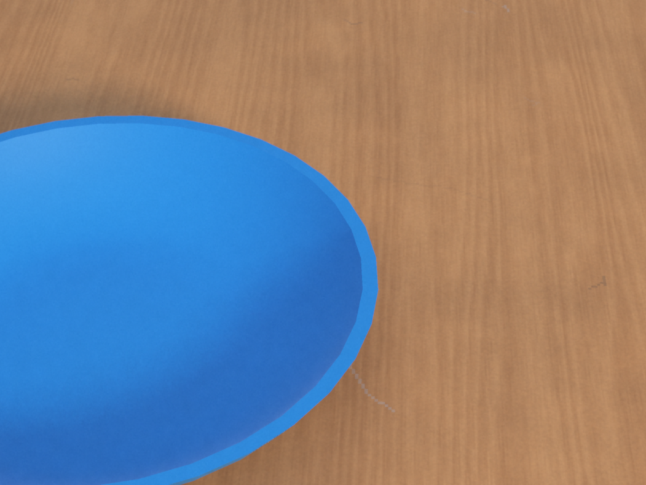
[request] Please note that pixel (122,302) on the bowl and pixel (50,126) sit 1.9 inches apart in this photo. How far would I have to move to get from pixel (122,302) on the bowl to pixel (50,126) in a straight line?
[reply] The vector from pixel (122,302) on the bowl to pixel (50,126) has a length of 1.9 inches.
